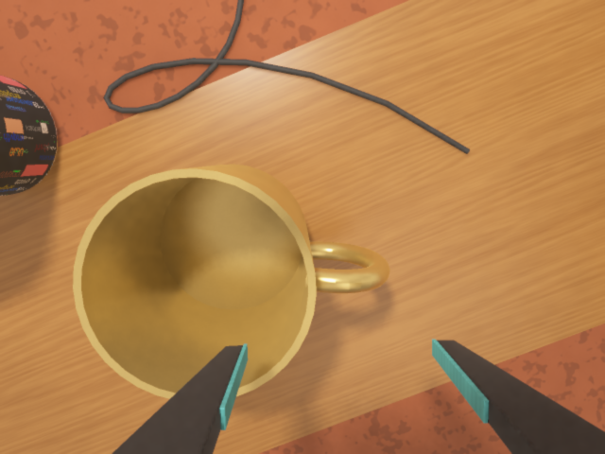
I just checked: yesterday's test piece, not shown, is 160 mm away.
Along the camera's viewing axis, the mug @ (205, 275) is 259 mm out.
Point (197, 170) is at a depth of 154 mm.
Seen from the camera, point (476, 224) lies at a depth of 261 mm.
